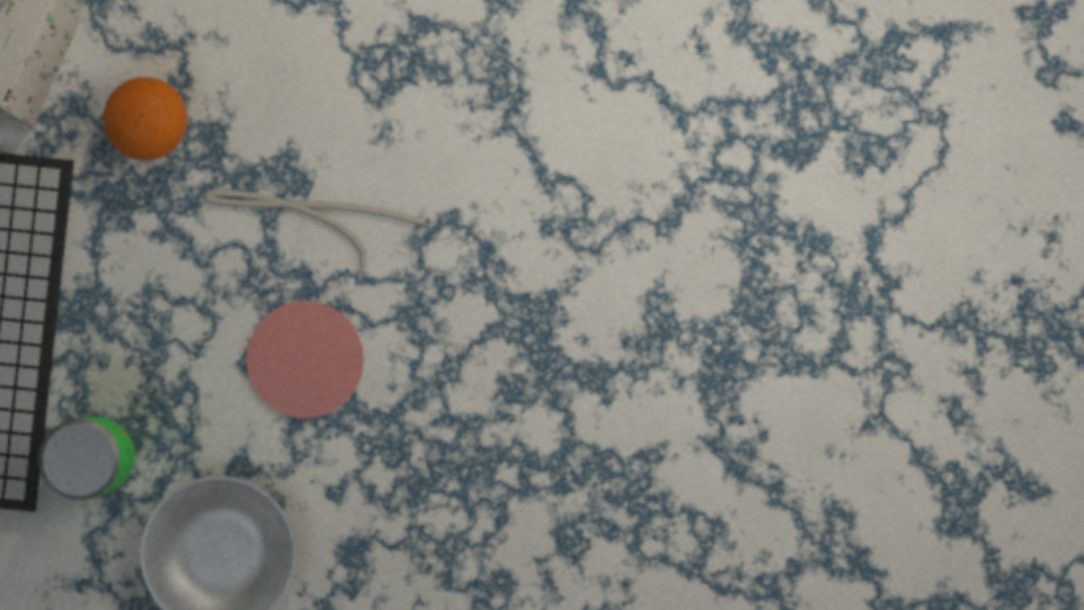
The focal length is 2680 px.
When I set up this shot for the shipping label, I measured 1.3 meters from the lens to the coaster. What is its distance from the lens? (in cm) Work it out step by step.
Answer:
Depth: about 130.0 cm, as given
So the depth is 130.0 cm.
